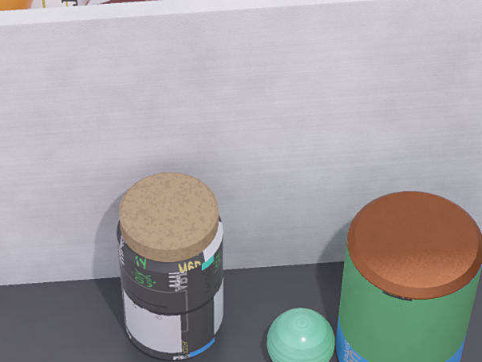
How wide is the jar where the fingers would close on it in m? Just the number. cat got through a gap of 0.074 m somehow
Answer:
0.058
